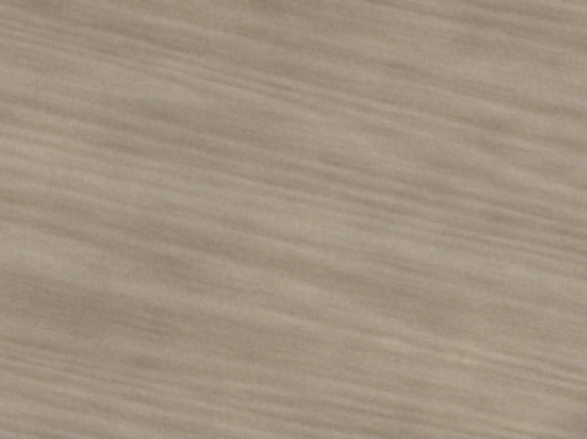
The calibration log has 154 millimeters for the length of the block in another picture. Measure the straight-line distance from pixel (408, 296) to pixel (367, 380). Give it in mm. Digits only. 33
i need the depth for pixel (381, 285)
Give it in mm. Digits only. 260
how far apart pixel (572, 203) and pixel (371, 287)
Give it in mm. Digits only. 71
